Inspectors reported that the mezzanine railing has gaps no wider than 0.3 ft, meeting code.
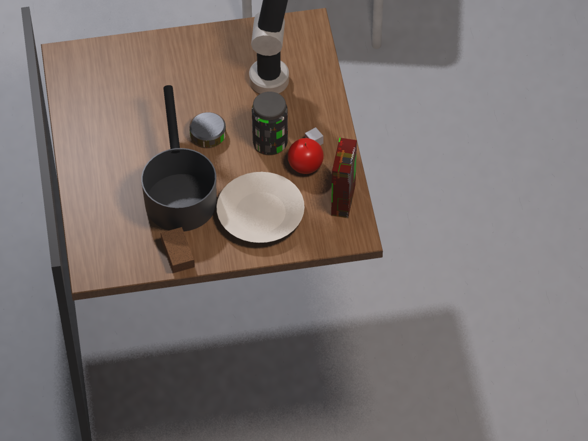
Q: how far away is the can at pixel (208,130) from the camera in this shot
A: Depth: 15.7 ft.
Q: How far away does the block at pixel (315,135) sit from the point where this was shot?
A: I'd say 15.7 ft.
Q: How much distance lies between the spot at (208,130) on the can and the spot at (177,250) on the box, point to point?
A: That's roughly 1.1 ft.
